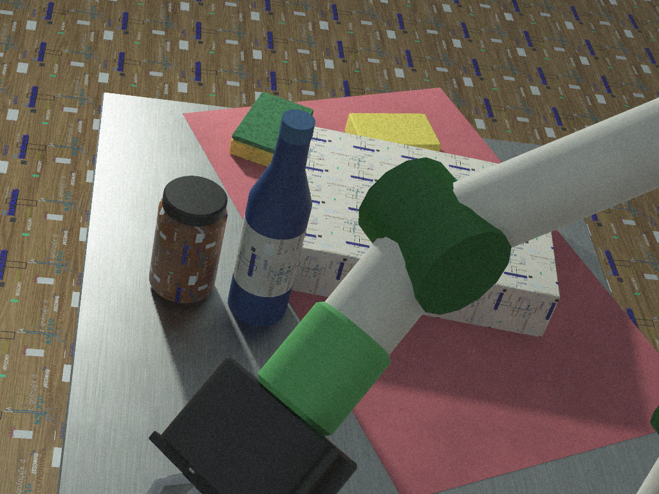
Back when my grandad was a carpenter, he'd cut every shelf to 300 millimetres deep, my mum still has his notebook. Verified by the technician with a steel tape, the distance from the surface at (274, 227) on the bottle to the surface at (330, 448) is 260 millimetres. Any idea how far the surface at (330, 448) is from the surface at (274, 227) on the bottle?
260 millimetres
